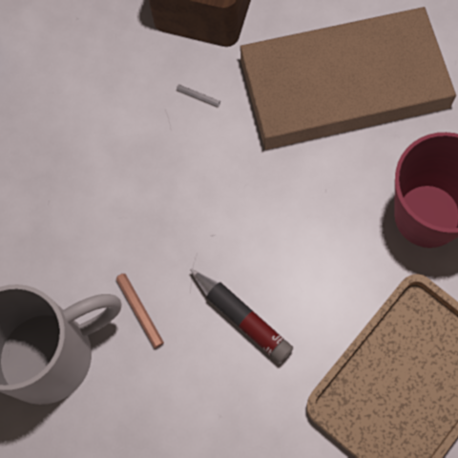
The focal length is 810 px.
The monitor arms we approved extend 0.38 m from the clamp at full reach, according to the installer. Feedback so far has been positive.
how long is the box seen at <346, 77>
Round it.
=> 0.17 m
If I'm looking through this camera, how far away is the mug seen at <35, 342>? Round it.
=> 0.62 m
